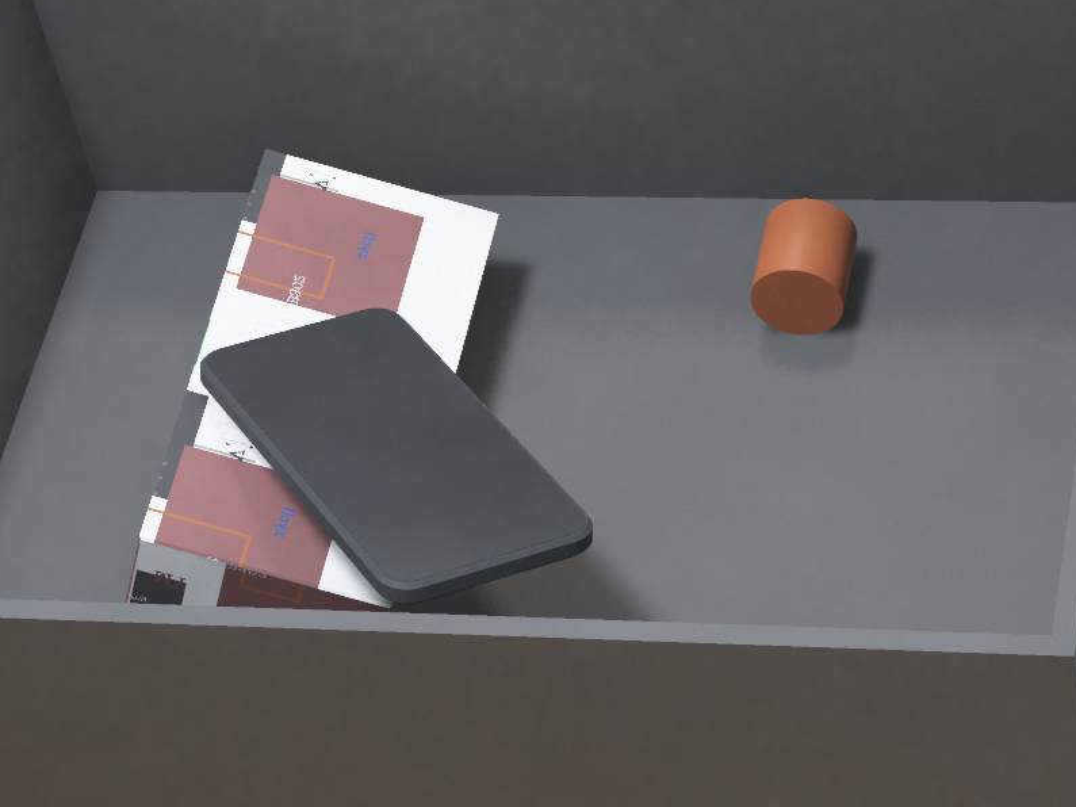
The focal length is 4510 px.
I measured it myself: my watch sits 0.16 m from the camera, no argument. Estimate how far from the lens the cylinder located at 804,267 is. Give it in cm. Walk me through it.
Physical span ≈ 4.5 cm
Opposite edges: (790, 333), (817, 200)
Span in the image = √((817 - 790)² + (333 - 200)²) = 136 px
Depth = focal length · physical span / span in the image = 4510 · 4.5 / 136 = 149.2 cm
